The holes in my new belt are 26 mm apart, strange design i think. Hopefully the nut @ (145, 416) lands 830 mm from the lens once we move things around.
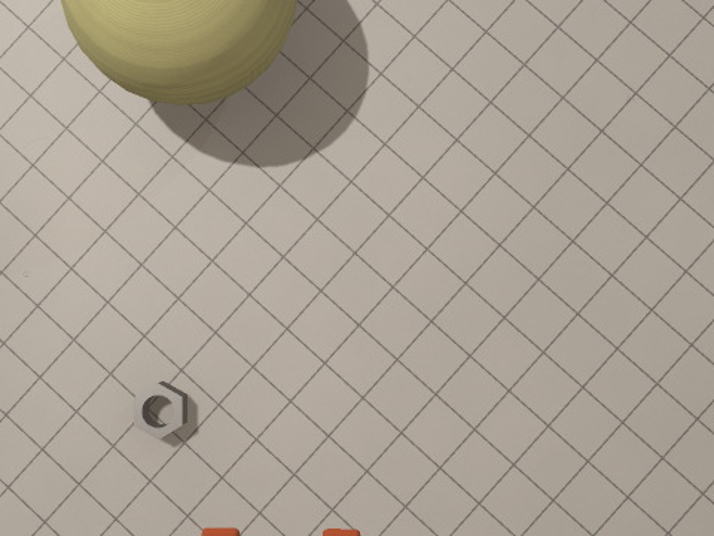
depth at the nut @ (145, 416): 213 mm.
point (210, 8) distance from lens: 172 mm.
